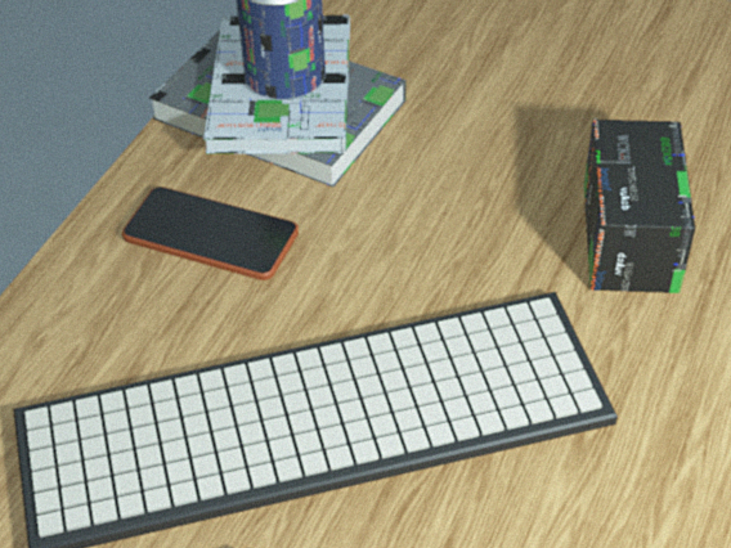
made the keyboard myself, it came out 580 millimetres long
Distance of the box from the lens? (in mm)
1365
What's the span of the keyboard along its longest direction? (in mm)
580
